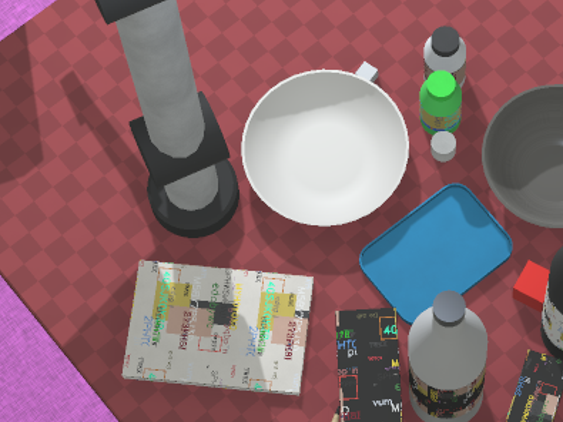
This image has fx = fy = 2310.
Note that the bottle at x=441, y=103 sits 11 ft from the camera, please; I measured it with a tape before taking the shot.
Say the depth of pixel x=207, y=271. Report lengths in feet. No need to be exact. 11
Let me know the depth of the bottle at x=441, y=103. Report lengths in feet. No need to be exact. 11
